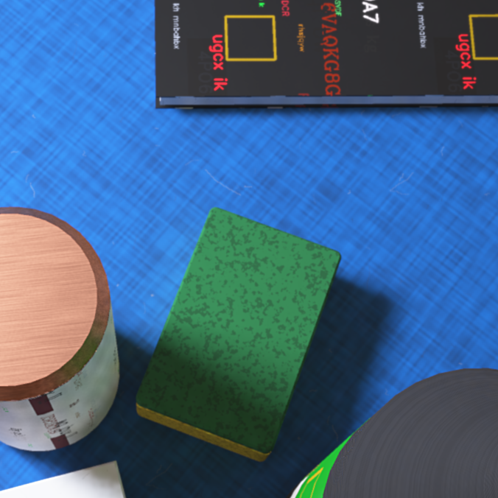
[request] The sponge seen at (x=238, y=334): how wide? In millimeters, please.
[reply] approx. 58 mm
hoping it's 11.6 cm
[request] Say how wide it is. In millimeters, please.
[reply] approx. 58 mm
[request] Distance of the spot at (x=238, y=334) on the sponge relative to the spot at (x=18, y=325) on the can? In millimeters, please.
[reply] approx. 122 mm
